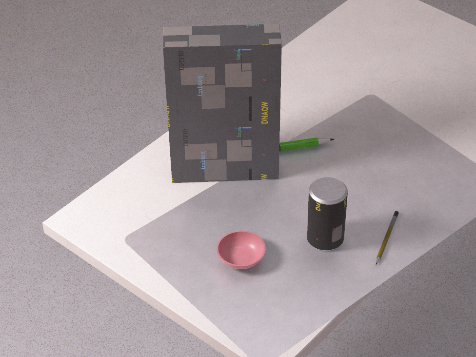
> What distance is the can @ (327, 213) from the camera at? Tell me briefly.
1.94 m, roughly.
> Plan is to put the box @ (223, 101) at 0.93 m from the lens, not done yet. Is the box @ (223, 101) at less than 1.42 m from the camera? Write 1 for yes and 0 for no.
0
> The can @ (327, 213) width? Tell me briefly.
It's about 0.06 m across.
